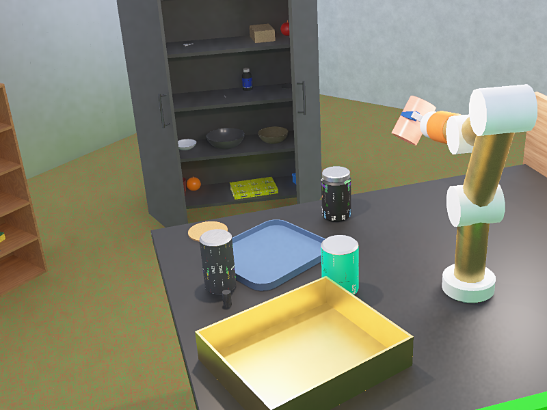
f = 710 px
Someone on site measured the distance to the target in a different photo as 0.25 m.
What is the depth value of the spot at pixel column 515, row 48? About 4.12 m.
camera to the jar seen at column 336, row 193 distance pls About 1.67 m.
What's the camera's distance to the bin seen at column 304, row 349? About 1.27 m.
